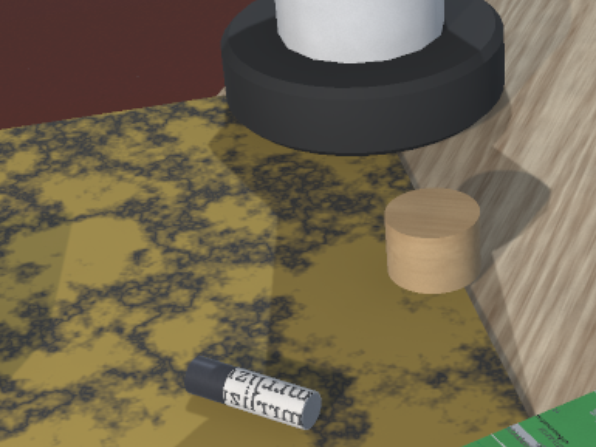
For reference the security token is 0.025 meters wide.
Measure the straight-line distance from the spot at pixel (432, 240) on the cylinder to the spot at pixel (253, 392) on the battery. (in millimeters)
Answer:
100
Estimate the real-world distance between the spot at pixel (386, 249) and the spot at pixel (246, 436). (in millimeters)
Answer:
128
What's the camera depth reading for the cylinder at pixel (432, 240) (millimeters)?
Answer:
628
